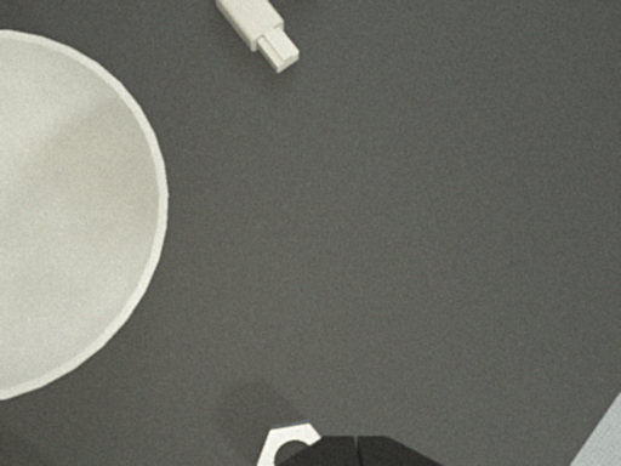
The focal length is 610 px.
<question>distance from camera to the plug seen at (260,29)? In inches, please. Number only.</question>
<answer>10.3</answer>
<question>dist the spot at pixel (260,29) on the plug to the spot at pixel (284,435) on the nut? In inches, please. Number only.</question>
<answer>6.6</answer>
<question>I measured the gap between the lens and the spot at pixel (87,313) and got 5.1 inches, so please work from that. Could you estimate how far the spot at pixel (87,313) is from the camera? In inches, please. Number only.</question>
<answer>5.1</answer>
